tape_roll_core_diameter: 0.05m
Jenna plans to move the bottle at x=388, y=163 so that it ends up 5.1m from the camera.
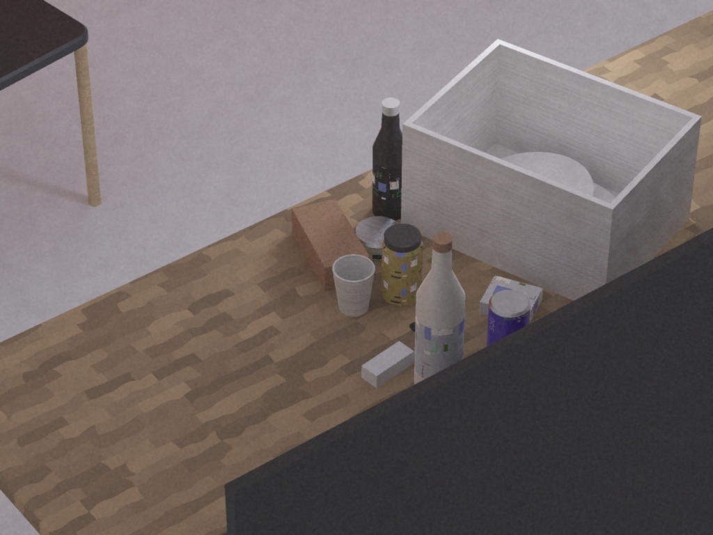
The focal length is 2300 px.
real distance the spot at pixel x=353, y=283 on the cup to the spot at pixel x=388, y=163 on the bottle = 0.27m
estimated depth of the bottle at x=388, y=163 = 3.89m
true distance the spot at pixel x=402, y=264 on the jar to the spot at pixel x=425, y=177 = 0.2m
